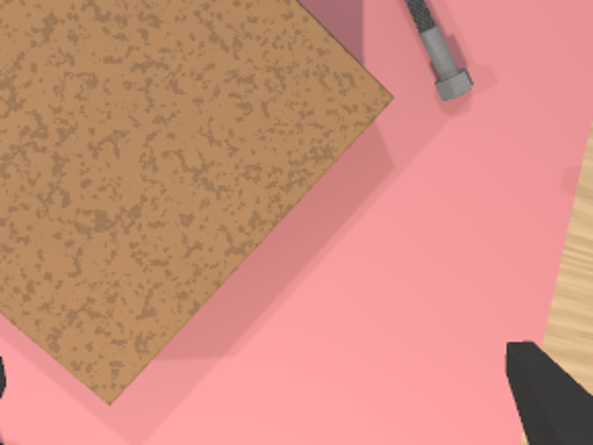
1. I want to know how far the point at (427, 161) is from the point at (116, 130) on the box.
12.3 cm
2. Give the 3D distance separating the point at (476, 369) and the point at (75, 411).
15.3 cm
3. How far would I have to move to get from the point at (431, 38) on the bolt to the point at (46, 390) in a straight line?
18.8 cm
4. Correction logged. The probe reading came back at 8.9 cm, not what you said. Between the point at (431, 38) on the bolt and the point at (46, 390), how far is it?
8.9 cm
